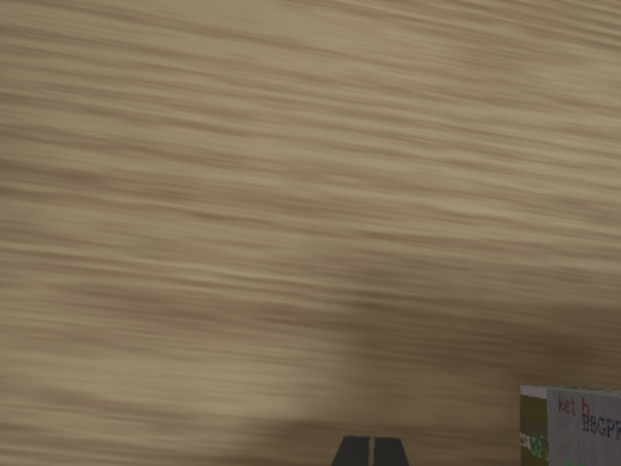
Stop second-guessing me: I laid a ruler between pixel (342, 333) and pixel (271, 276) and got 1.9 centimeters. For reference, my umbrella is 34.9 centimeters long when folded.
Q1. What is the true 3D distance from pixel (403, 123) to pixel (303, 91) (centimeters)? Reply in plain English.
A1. The vector from pixel (403, 123) to pixel (303, 91) has a length of 2.4 centimeters.

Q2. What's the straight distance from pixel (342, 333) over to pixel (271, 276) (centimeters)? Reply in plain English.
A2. The distance from pixel (342, 333) to pixel (271, 276) is 1.9 centimeters.

